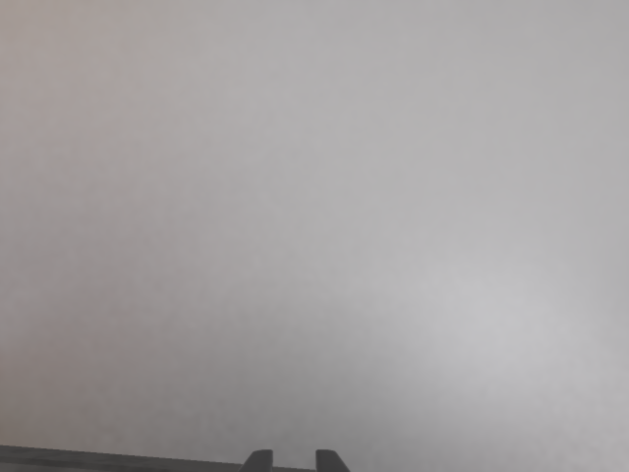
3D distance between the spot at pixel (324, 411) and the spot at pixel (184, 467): 60 centimeters
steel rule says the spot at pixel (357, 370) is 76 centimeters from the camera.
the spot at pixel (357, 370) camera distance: 76 centimeters
